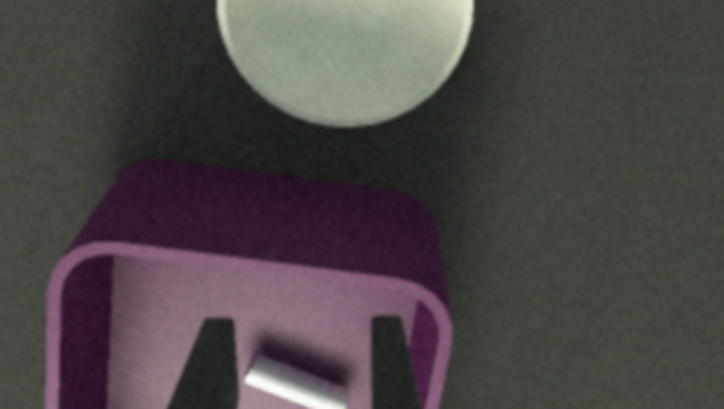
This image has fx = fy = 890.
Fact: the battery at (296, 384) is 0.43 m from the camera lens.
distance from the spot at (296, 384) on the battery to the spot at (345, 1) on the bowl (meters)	0.18
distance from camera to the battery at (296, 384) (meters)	0.43
